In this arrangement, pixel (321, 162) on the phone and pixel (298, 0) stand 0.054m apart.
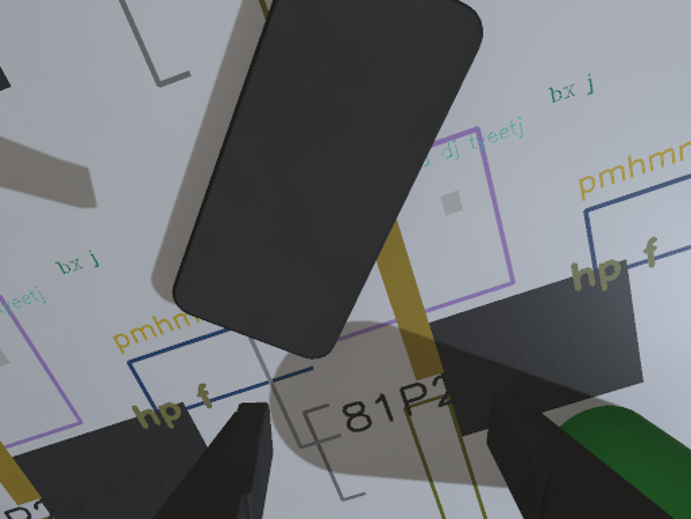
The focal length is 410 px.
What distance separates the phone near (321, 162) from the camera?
0.156m
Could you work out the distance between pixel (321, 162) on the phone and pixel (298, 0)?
0.054m
